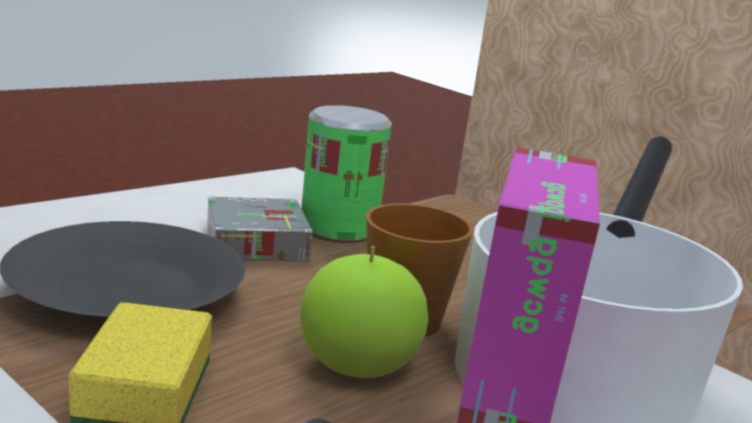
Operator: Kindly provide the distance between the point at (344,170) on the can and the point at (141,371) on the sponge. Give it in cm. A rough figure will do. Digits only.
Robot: 33
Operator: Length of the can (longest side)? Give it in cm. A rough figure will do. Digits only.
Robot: 12
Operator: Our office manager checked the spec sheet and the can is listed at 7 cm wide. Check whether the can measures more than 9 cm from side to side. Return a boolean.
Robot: False
